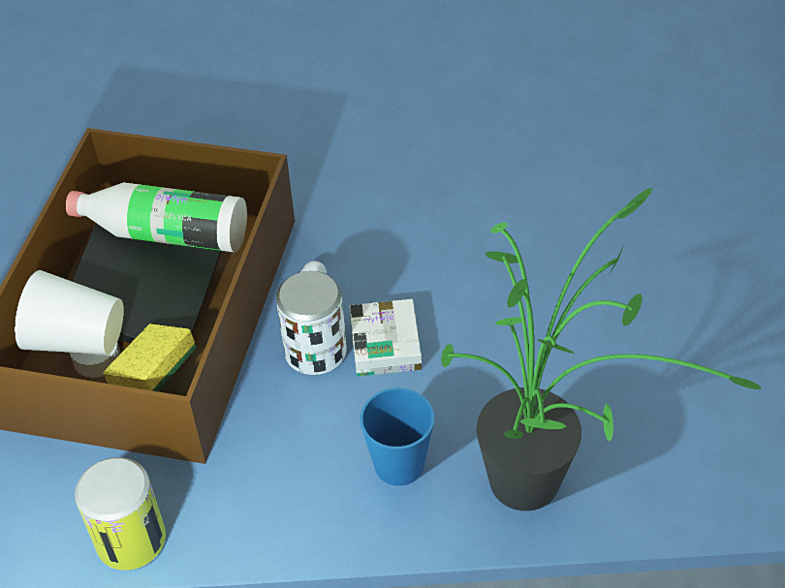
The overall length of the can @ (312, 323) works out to 0.12m.
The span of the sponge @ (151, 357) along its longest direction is 0.09m.
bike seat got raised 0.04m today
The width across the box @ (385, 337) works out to 0.08m.
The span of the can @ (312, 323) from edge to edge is 0.07m.
